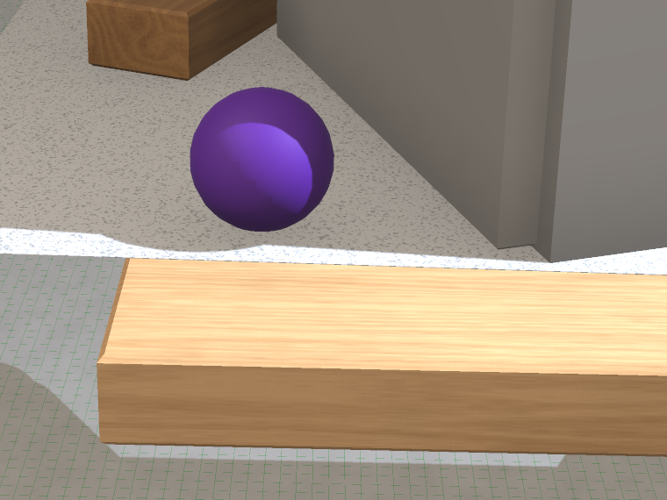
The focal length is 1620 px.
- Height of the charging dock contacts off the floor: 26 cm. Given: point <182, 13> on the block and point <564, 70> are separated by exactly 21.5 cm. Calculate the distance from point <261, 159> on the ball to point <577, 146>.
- Around 9.8 cm.
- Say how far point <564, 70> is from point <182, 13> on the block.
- 21.5 cm.
